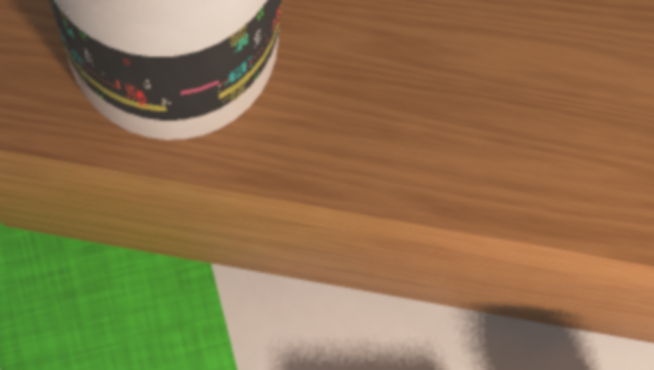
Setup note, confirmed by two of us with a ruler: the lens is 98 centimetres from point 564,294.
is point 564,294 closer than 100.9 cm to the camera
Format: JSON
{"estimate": true}
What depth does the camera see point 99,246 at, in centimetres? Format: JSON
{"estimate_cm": 108.6}
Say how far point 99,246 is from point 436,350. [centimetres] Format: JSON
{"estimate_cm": 16.8}
